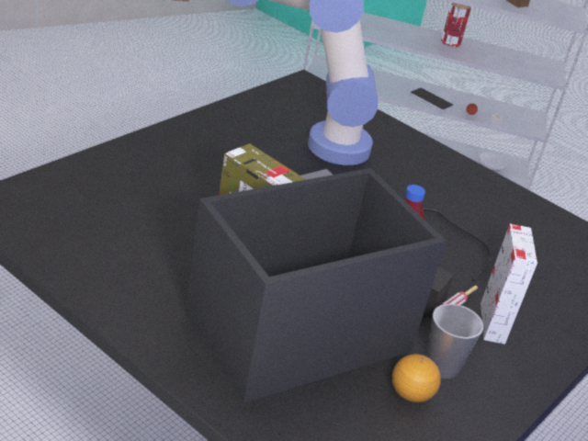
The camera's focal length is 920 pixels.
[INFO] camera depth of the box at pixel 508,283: 1.43 m.
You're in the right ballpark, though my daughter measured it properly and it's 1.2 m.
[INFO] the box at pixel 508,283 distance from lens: 1.2 m.
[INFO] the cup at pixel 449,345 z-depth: 1.14 m.
